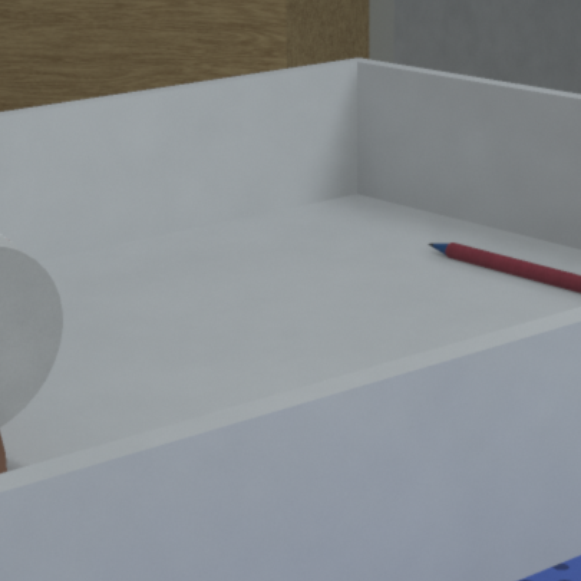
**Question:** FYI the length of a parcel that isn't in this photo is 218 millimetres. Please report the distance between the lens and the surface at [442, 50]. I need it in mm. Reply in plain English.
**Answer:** The z-distance from the camera to the surface at [442, 50] is 5704 millimetres.

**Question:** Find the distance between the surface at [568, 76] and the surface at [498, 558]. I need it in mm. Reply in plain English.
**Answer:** The vector from the surface at [568, 76] to the surface at [498, 558] has a length of 4771 millimetres.

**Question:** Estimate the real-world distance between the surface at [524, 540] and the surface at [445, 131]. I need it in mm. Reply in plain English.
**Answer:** Measured point to point, the surface at [524, 540] and the surface at [445, 131] are 434 millimetres apart.

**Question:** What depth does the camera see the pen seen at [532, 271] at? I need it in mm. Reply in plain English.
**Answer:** The pen seen at [532, 271] is at a depth of 813 millimetres.

